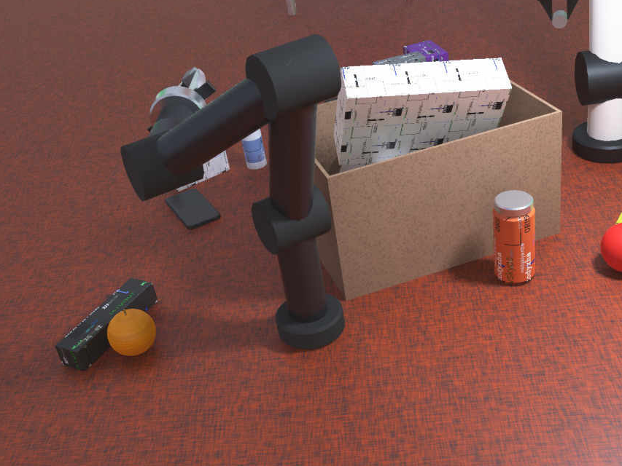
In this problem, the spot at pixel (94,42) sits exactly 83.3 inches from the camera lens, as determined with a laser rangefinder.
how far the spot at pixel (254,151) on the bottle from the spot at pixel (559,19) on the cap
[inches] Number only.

23.9

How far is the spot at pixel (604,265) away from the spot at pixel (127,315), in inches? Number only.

23

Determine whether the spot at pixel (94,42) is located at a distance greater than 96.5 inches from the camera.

No

